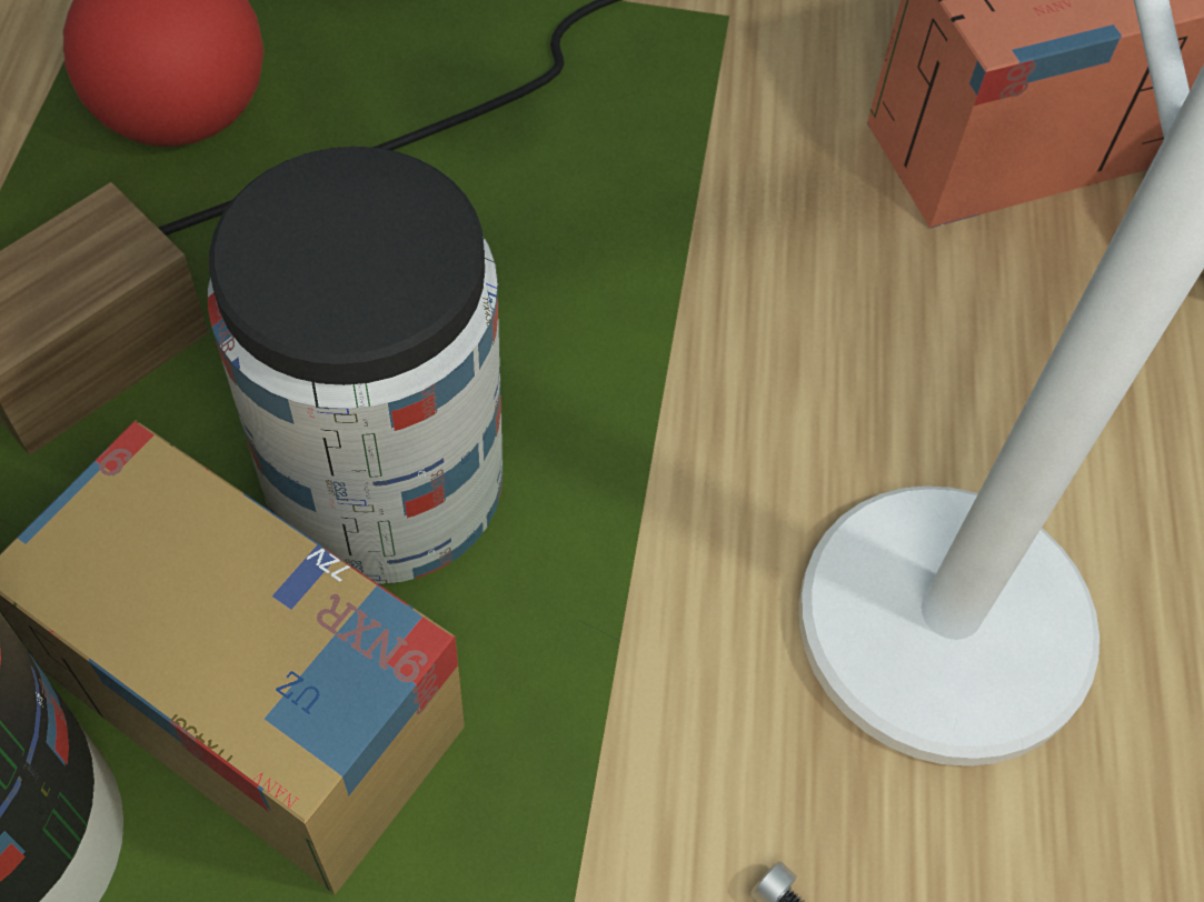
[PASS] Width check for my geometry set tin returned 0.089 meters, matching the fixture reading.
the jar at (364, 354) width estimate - 0.085 meters
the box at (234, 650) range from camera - 0.447 meters
